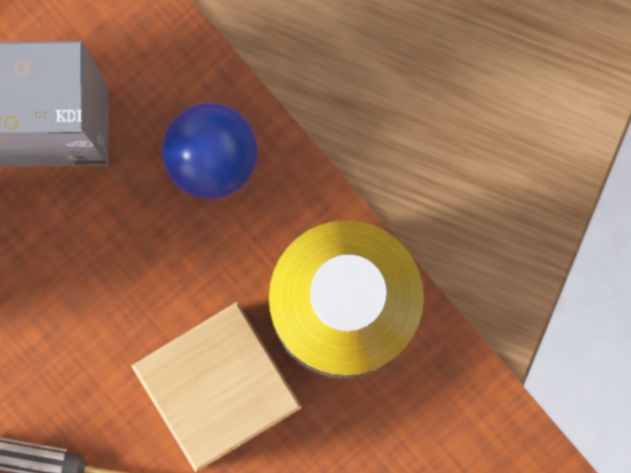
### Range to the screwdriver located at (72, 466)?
1.45 m

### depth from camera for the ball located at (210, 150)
1.43 m

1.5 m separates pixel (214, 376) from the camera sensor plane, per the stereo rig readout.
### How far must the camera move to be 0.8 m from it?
0.7 m

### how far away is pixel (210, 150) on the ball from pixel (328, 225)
0.11 m

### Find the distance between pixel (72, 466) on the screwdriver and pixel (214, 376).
0.09 m

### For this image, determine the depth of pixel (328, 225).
1.43 m

